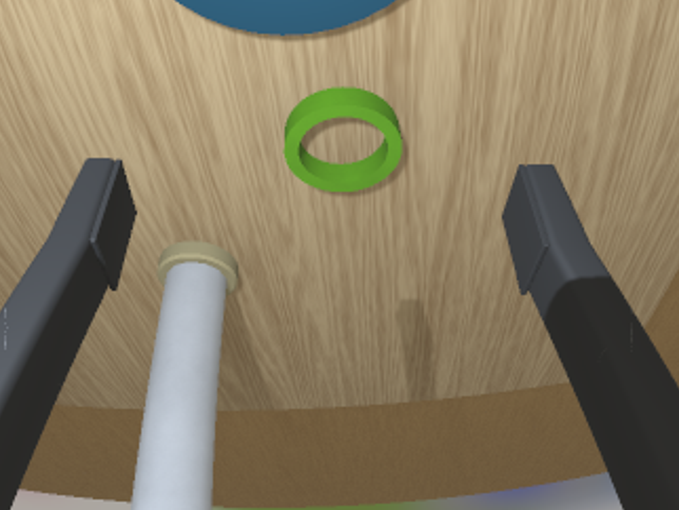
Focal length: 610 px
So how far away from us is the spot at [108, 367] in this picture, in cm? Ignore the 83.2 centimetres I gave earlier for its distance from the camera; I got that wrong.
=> 88 centimetres
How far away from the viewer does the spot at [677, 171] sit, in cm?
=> 58.1 centimetres
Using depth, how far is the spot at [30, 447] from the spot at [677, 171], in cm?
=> 64.9 centimetres
